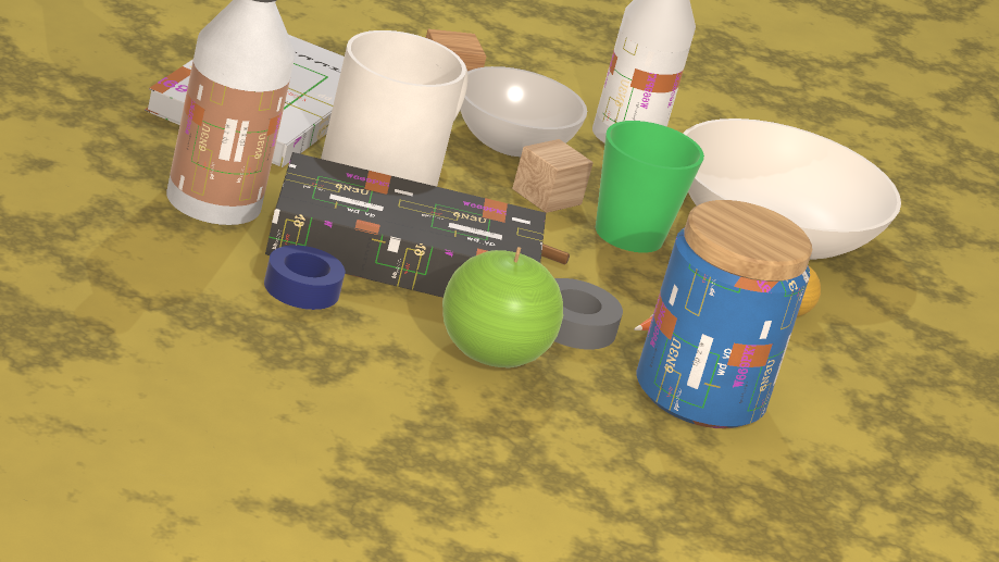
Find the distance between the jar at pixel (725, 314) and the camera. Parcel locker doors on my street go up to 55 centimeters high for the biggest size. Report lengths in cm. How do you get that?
Physical size ~ 8.7 cm
Opposite edges: (660, 294), (790, 335)
Size in the image = sqrt((790 - 660)**2 + (335 - 294)**2) = 136 px
Focal length ~ 2830 px
Depth = focal length * physical size / size in the image = 2830 * 8.7 / 136 = 181.0 cm
